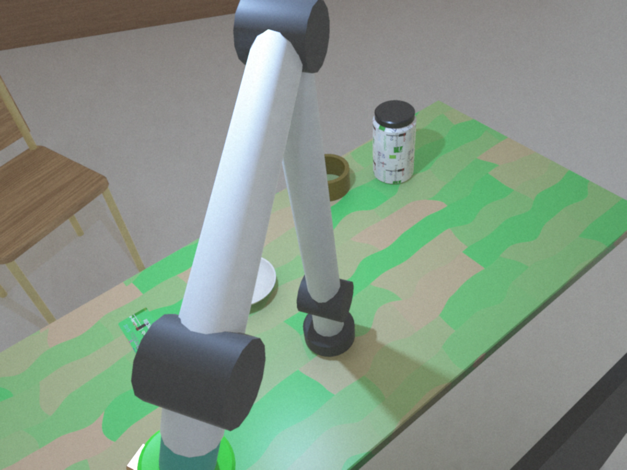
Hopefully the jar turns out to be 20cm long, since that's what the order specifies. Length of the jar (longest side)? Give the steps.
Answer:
Depth ≈ 111.6 cm
Endpoints: (394, 100), (394, 183)
Span in the image = 183 - 100 = 83 px
Focal length ≈ 570 px
Real span = depth · span in the image / focal length = 111.6 · 83 / 570 = 16.3 cm
